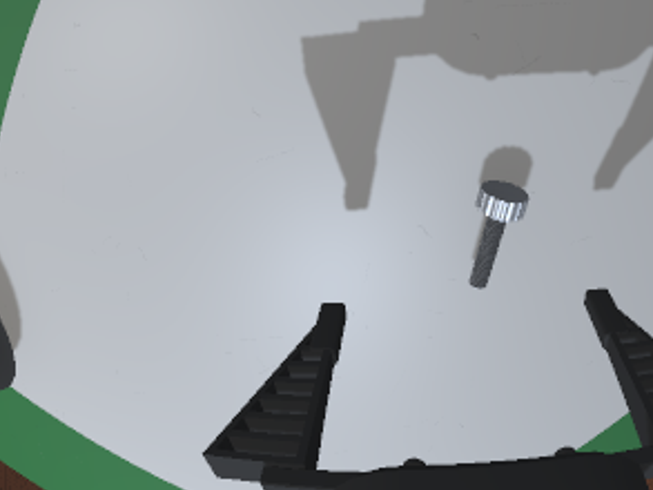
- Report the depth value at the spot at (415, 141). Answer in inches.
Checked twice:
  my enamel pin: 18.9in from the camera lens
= 7
